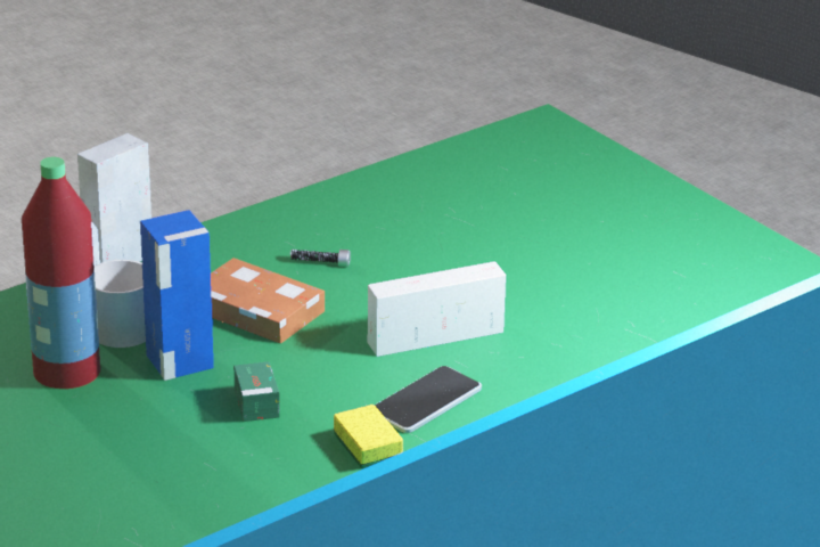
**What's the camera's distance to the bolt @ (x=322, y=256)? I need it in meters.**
3.42 metres

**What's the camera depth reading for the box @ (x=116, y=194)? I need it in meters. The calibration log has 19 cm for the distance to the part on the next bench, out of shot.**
3.34 metres

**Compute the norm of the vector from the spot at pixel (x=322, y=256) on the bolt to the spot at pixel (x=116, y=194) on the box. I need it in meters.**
0.3 metres

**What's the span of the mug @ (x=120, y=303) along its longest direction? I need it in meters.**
0.12 metres

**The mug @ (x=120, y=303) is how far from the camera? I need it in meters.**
3.2 metres

